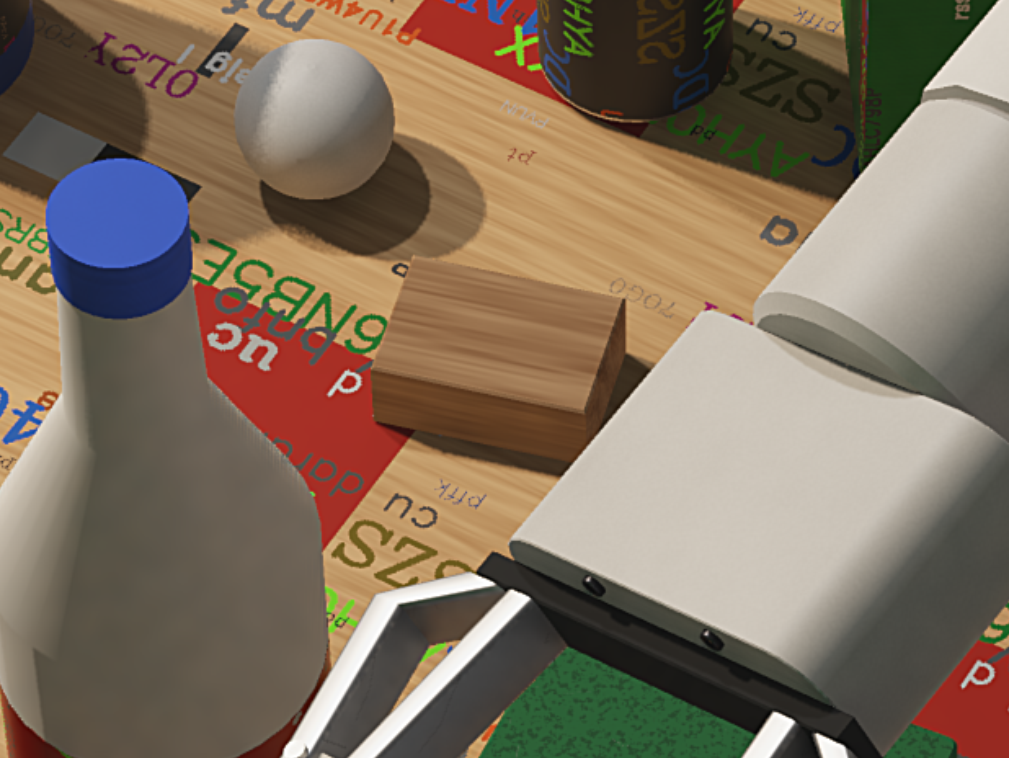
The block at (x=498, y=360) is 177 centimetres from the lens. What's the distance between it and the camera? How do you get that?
Distance = 177.0 cm (as stated)
There's nothing to calculate: the depth is 177.0 cm.
